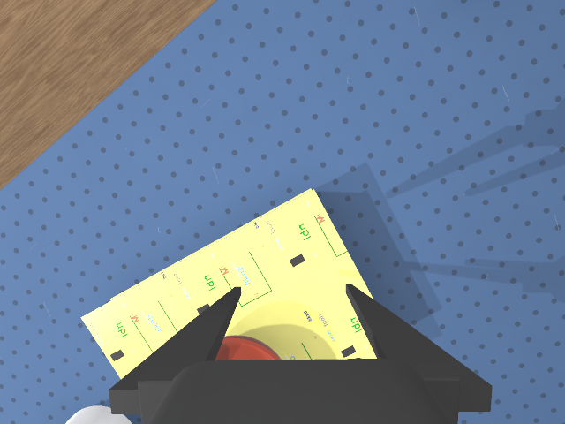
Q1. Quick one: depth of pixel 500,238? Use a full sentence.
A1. Seen from the camera, pixel 500,238 lies at a depth of 23.1 centimeters.

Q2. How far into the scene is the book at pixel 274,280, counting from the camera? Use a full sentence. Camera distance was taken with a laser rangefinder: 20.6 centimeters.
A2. The book at pixel 274,280 has a depth from the camera of 20.6 centimeters.

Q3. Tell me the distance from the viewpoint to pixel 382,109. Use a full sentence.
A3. Along the camera's viewing axis, pixel 382,109 is 22.3 centimeters out.

